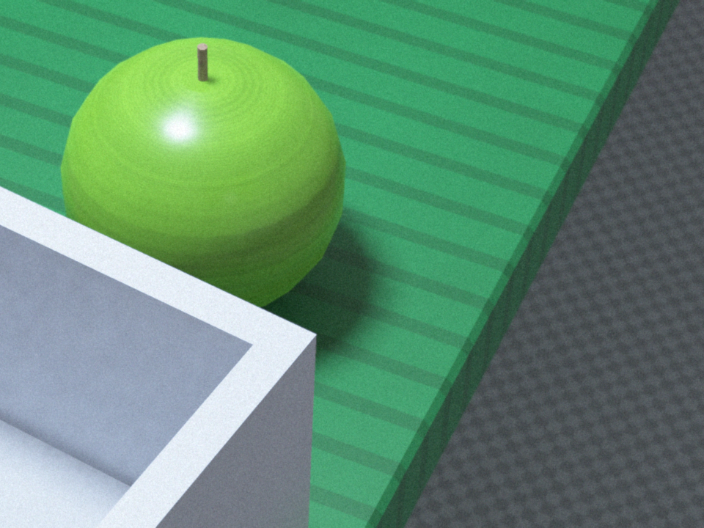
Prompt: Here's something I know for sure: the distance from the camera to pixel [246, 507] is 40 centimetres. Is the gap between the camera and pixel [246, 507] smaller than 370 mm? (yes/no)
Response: No.

